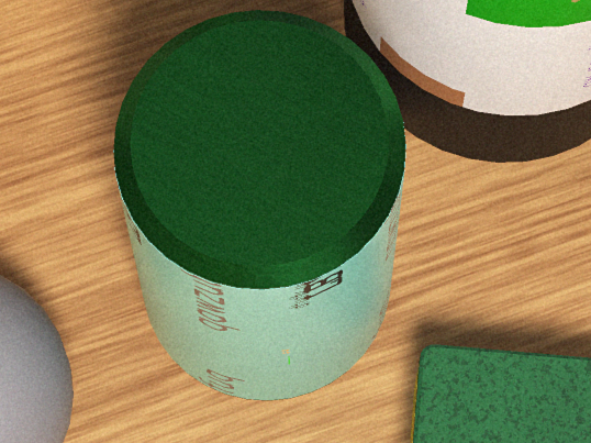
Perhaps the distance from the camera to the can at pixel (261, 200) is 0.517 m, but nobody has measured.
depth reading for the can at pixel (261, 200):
0.591 m
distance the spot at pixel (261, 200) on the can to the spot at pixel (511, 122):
0.118 m
